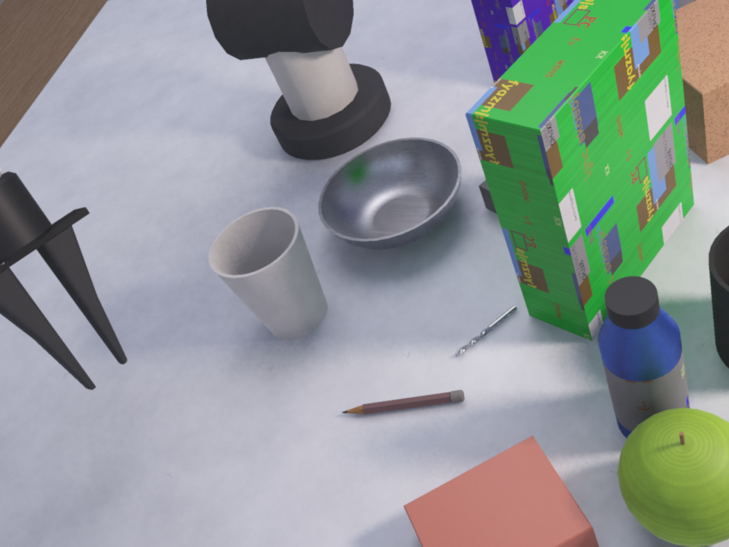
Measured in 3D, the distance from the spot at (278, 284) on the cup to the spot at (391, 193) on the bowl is 0.194 m.
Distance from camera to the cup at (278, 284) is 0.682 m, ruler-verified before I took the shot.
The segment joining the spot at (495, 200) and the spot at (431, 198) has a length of 0.223 m.
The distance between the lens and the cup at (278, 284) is 0.682 m.
